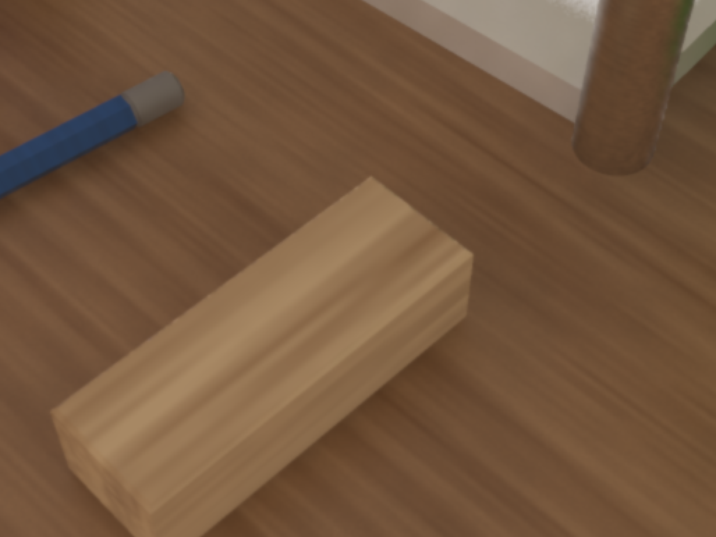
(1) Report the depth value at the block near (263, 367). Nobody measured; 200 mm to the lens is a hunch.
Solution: 234 mm
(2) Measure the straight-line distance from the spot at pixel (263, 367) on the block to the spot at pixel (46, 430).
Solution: 47 mm
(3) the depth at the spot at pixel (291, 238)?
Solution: 252 mm
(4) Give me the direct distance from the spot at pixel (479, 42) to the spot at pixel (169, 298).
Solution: 95 mm
